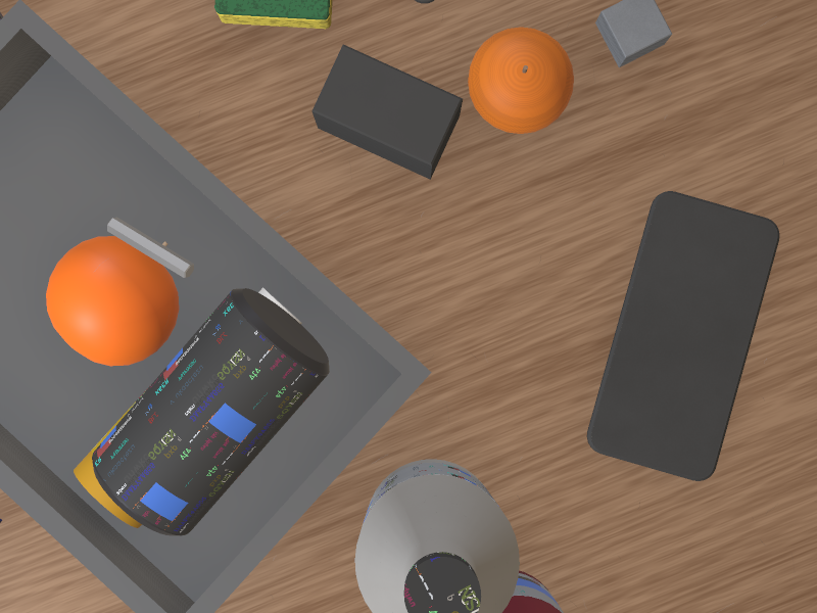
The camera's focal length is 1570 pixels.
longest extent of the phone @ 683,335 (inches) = 6.2
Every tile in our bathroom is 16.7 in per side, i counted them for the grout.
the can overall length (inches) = 5.2
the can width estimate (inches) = 2.5
